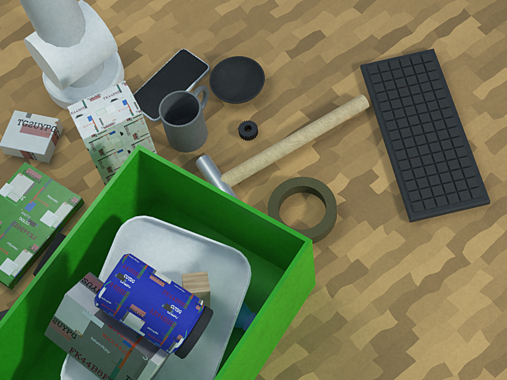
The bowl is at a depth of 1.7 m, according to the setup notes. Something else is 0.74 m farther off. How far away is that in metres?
2.44 m.
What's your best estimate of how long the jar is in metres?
0.15 m.
